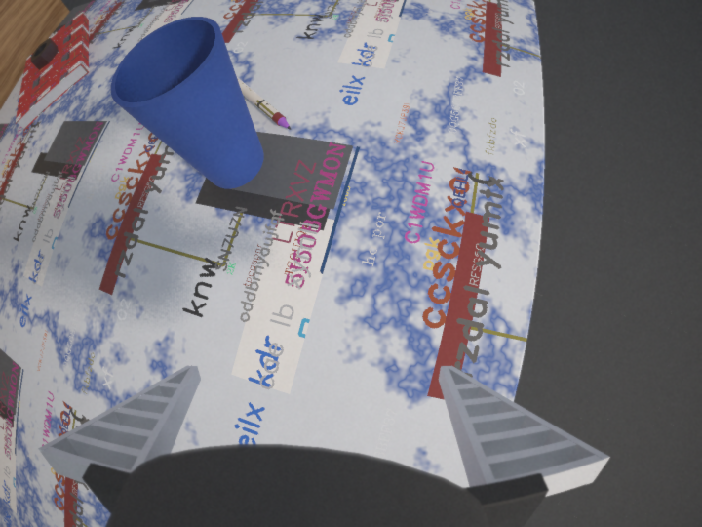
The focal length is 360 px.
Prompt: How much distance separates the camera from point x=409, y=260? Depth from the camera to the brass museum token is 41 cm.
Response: 22 cm

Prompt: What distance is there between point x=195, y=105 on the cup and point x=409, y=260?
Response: 15.2 cm

